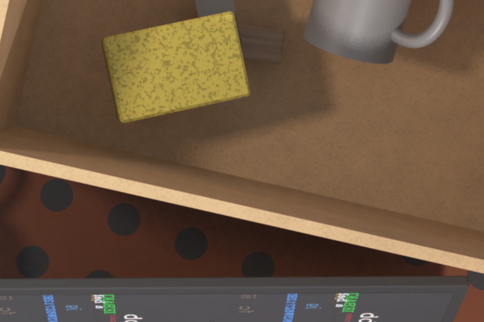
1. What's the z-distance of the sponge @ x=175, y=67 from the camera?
About 39.5 inches from the camera.
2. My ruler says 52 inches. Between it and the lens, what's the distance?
According to the information above, 52 inches.
